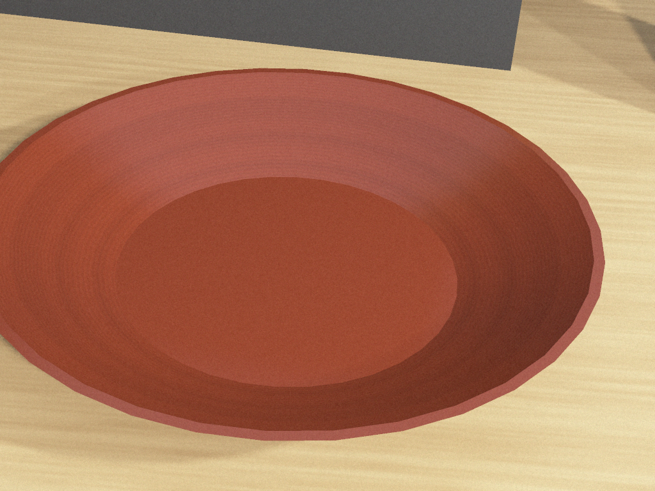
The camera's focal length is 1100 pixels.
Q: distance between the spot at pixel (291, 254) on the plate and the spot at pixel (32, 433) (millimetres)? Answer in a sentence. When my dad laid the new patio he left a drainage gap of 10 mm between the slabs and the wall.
That's roughly 95 mm.

